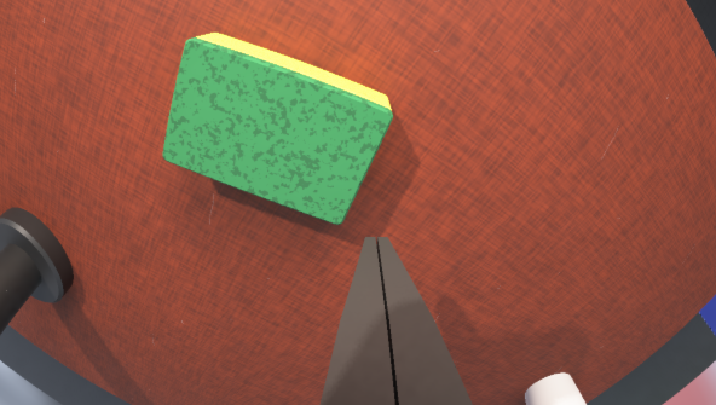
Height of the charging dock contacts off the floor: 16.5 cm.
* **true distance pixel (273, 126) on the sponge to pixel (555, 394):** 33 cm.
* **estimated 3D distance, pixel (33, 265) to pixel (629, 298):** 48.7 cm.
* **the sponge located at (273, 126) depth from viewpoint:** 14.4 cm.
